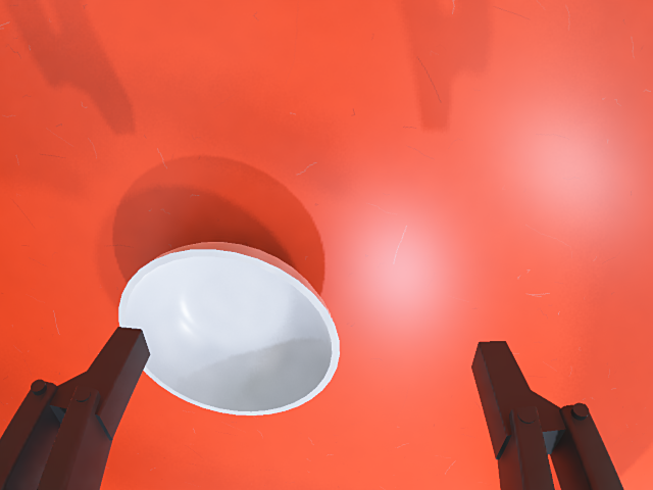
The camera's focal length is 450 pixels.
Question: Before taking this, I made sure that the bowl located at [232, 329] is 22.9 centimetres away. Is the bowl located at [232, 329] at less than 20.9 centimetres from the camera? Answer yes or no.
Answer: no

